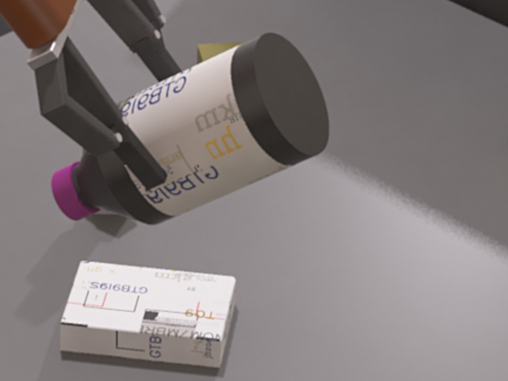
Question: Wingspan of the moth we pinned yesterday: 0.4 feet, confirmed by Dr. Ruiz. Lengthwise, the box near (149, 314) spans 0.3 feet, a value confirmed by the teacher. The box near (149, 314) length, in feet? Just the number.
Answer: 0.3

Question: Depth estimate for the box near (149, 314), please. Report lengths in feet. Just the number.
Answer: 4.5

